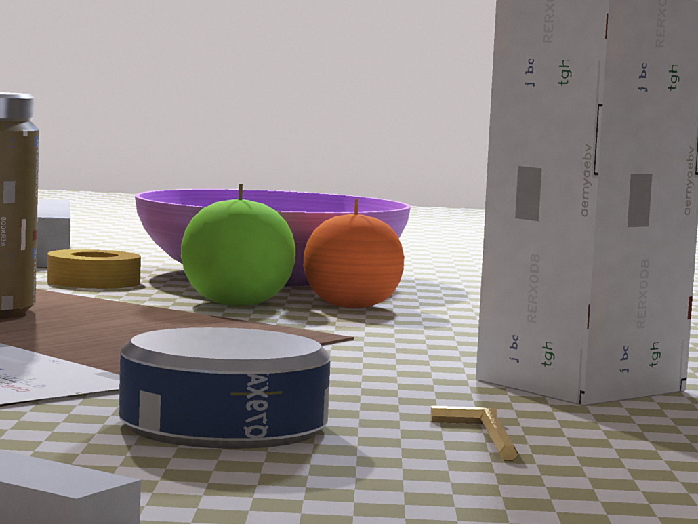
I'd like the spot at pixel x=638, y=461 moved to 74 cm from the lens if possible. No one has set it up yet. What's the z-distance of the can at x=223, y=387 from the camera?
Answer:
61.3 cm
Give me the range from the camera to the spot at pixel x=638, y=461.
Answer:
62.8 cm
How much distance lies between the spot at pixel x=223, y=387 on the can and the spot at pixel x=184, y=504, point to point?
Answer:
8.4 cm
